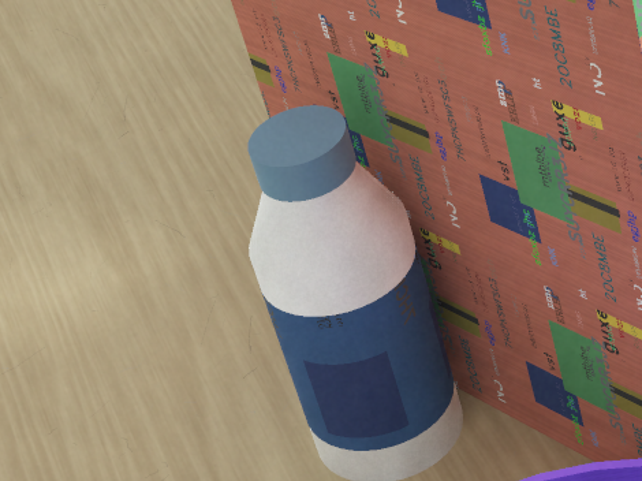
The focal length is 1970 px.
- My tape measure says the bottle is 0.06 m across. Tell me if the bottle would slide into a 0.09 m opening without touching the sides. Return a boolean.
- true
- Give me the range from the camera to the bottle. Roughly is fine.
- The bottle sits 0.73 m from the camera.
